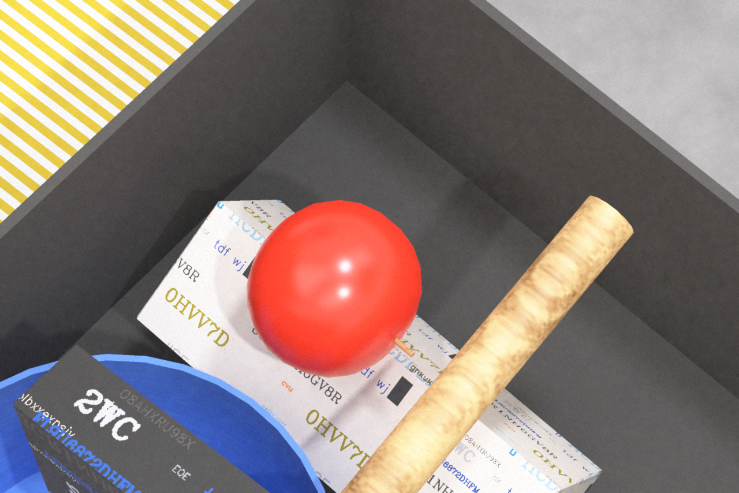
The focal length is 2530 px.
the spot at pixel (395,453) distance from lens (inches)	41
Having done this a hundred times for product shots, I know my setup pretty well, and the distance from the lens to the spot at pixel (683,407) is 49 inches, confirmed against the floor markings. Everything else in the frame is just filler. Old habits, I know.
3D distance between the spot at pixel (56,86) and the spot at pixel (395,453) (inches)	14
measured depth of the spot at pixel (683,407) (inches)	49
